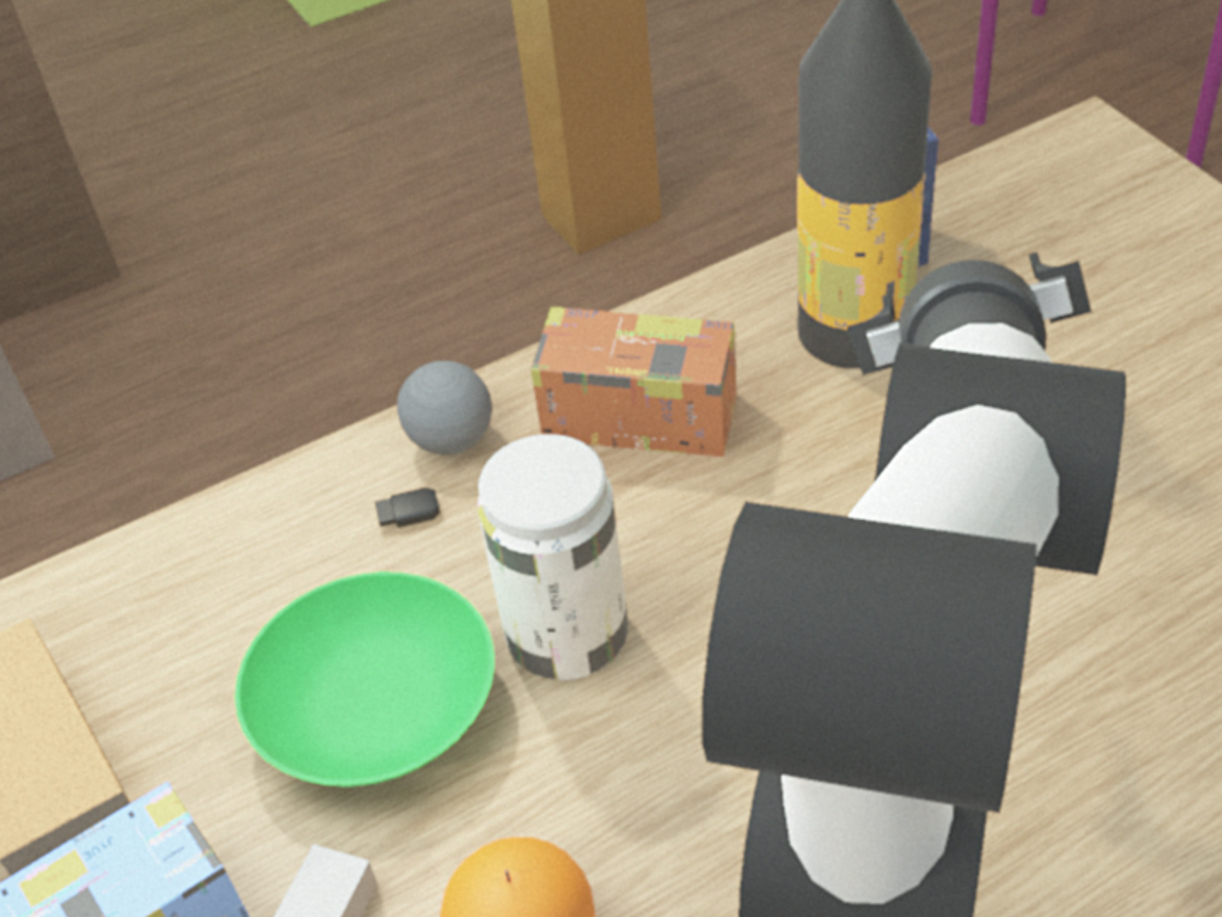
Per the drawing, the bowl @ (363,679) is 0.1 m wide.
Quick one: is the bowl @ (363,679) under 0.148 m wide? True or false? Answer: True.
